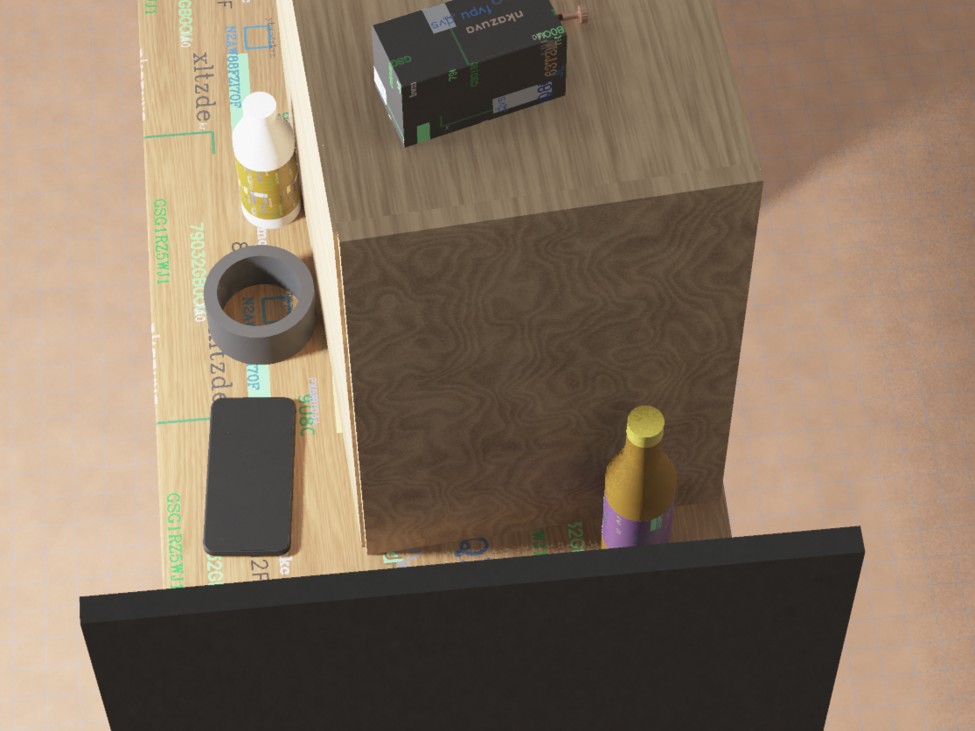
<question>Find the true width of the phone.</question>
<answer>around 0.08 m</answer>
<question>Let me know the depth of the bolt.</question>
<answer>around 2.18 m</answer>
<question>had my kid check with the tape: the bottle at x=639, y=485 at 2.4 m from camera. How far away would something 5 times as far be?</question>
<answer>12 m</answer>
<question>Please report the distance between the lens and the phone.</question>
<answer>around 2.58 m</answer>
